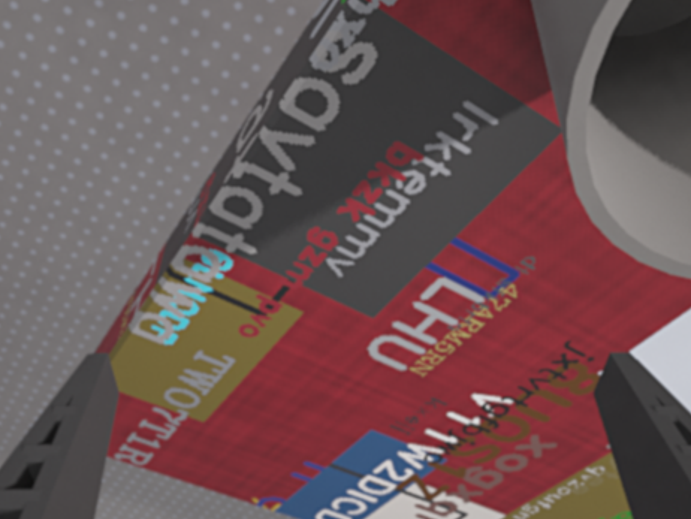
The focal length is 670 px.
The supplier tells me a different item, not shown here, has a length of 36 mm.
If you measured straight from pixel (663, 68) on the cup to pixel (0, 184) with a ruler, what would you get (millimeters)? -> 1174 mm.
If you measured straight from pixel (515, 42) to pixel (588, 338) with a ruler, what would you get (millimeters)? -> 130 mm.
